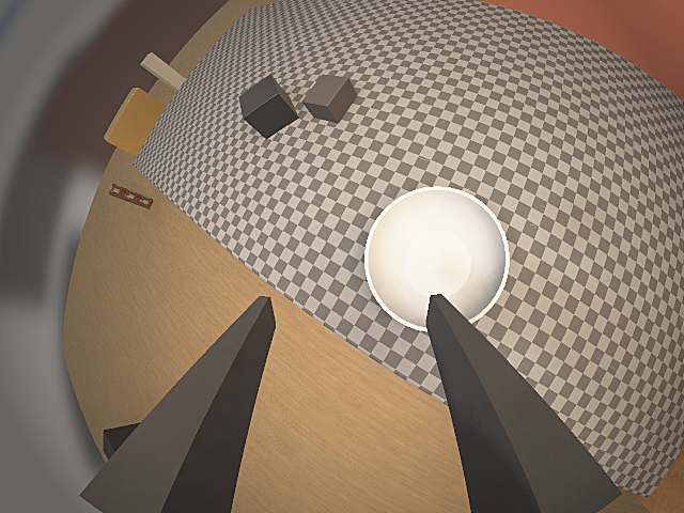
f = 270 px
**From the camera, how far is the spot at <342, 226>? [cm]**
27 cm.

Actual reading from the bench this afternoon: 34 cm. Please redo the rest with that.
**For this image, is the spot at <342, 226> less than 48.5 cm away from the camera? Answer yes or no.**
Yes.

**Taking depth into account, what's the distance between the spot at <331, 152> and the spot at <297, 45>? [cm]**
34.7 cm.

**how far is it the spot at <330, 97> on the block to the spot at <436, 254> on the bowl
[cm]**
25.8 cm.

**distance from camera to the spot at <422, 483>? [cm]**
106.7 cm.

